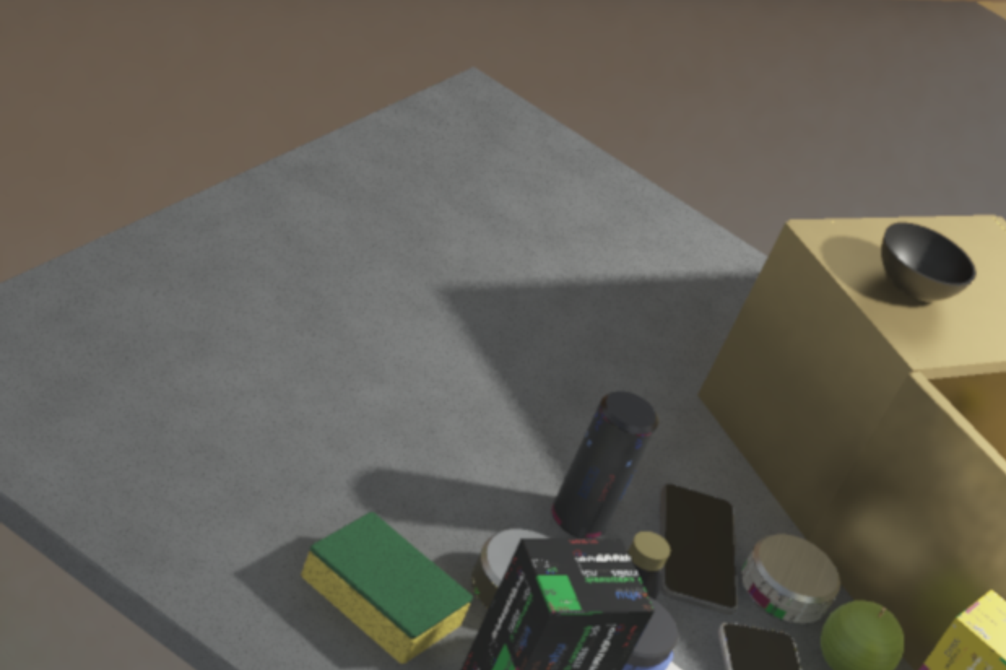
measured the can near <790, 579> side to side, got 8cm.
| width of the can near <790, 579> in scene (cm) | 8 |
